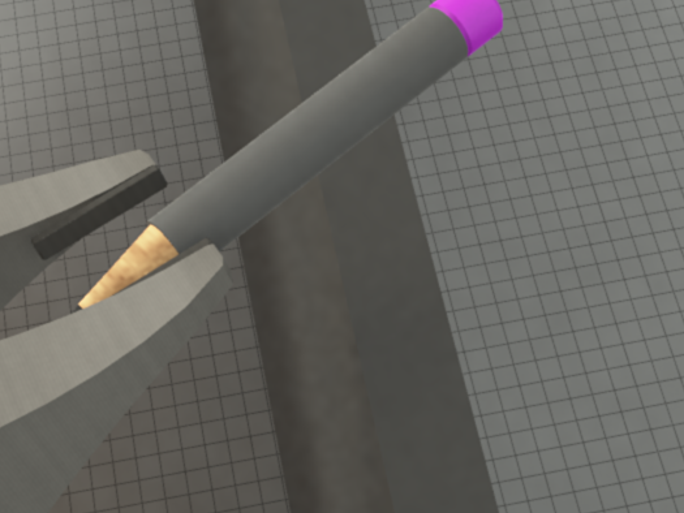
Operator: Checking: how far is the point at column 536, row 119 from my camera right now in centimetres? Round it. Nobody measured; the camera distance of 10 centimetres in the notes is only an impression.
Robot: 113 centimetres
